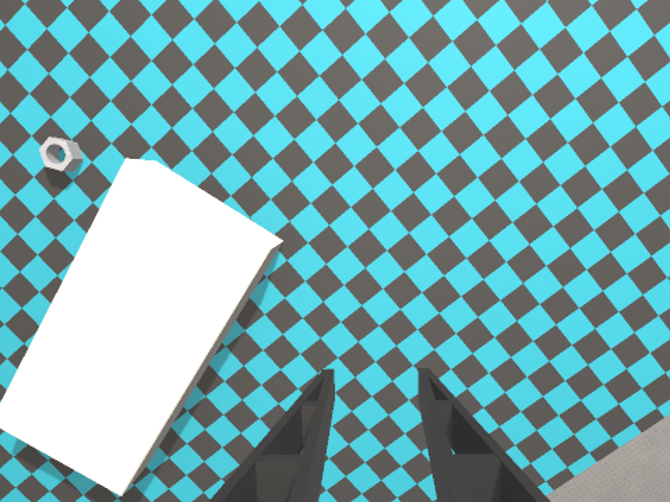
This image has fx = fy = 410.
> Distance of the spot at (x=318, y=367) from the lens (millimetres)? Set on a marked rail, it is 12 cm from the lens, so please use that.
120mm
